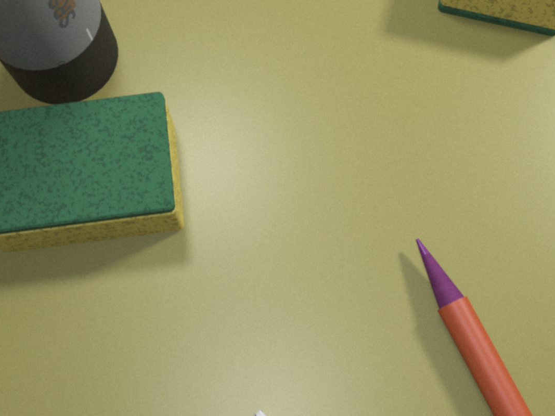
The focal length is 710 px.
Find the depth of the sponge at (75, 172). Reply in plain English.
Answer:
The sponge at (75, 172) is at a depth of 33.3 centimeters.
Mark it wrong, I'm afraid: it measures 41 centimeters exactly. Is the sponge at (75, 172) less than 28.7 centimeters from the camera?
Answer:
No
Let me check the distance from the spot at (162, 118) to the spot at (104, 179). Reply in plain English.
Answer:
The straight-line distance between the spot at (162, 118) and the spot at (104, 179) is 4.9 centimeters.
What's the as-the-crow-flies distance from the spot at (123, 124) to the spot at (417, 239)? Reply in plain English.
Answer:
Between the spot at (123, 124) and the spot at (417, 239), the distance is 19.1 centimeters.
